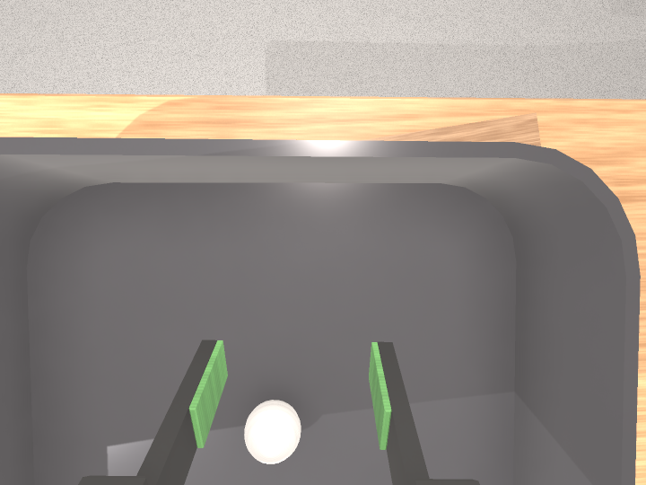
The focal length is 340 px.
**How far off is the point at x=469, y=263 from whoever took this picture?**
8.1 inches

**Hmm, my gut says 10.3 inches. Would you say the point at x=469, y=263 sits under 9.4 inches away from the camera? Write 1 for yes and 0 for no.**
1

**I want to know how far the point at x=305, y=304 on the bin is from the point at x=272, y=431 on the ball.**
2.6 inches

